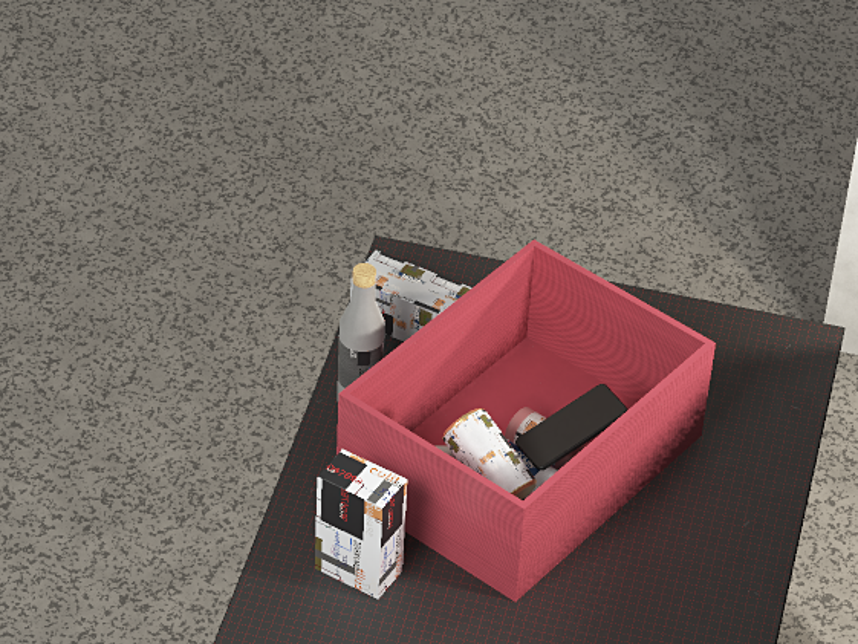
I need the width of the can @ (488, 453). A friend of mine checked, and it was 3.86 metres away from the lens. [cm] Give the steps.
Depth: about 386.0 cm (as stated)
Endpoints: (474, 470), (510, 444)
Size in pixels = sqrt((510 - 474)^2 + (470 - 444)^2) = 44 px
Focal length: about 3050 px
Real size = depth * size in pixels / focal length = 386.0 * 44 / 3050 = 5.6 cm
